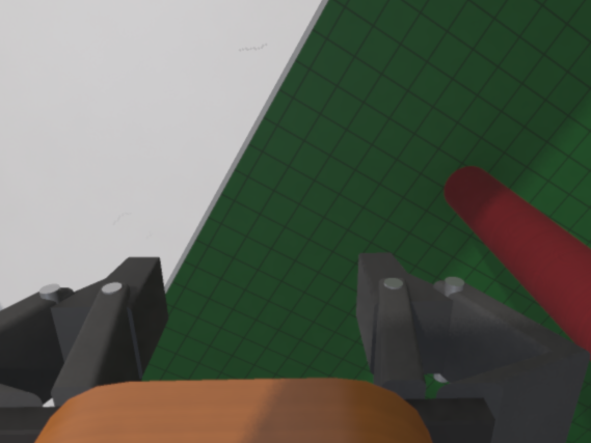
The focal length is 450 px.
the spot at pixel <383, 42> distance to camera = 73.4 centimetres.
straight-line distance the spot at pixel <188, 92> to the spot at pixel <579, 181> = 89.8 centimetres.
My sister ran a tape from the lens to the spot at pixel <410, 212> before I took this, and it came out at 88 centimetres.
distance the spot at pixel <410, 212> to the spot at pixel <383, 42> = 32.4 centimetres.
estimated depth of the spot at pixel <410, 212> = 88 centimetres.
